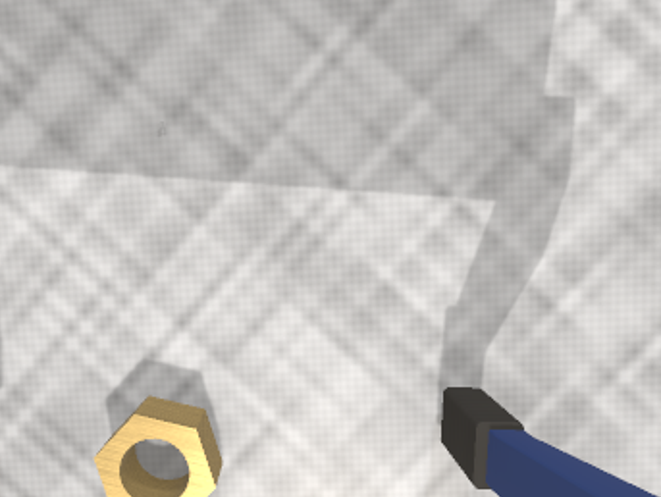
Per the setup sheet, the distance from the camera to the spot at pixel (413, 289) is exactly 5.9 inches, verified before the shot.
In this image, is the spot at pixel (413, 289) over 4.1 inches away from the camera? yes
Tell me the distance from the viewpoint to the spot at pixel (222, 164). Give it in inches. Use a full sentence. The spot at pixel (222, 164) sits 5.7 inches from the camera.
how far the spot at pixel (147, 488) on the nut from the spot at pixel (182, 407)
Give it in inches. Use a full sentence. The straight-line distance between the spot at pixel (147, 488) on the nut and the spot at pixel (182, 407) is 0.9 inches.
